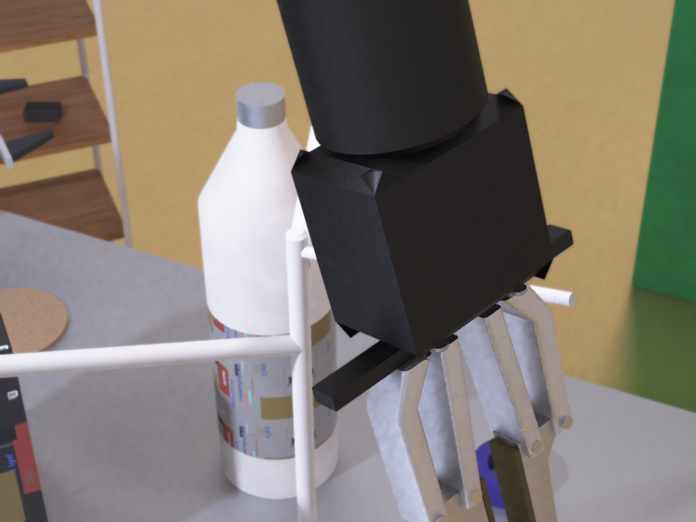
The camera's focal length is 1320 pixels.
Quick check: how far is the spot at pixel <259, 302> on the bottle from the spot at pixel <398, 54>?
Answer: 52.2cm.
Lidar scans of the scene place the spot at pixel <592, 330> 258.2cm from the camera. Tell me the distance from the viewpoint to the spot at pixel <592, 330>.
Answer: 258.2cm.
